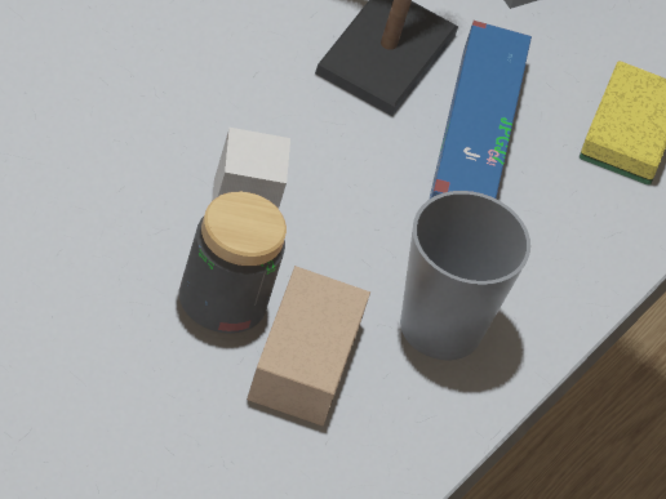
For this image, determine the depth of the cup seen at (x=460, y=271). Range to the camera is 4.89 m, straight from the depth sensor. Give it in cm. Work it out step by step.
Distance ~ 489.0 cm (given)
Answer: 489.0 cm
